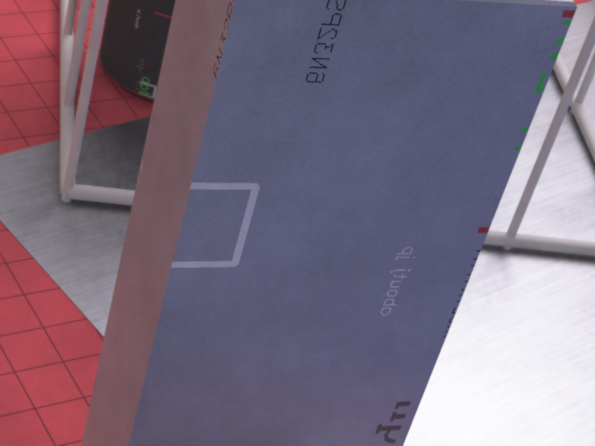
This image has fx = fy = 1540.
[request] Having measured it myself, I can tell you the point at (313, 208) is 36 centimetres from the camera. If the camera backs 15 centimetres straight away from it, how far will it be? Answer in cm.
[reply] That would be 51 centimetres.
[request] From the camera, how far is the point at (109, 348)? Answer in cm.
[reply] Measured from the camera, the point at (109, 348) is 41 centimetres away.
